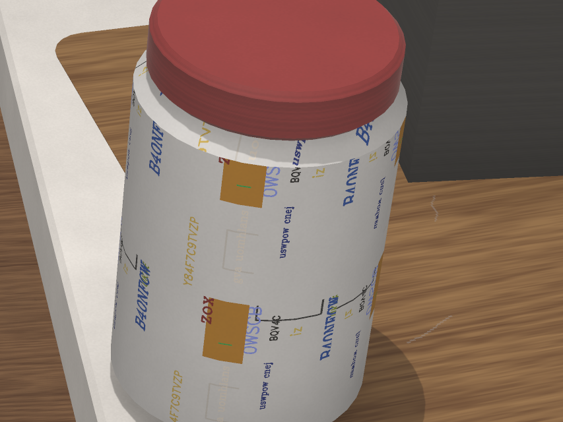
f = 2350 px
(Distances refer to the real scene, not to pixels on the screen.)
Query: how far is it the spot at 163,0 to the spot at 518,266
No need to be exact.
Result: 7 in
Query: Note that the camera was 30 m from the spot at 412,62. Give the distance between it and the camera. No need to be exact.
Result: That 30 m doesn't fit this picture. I'd estimate 30 in.
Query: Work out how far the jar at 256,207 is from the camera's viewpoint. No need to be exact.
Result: 24 in
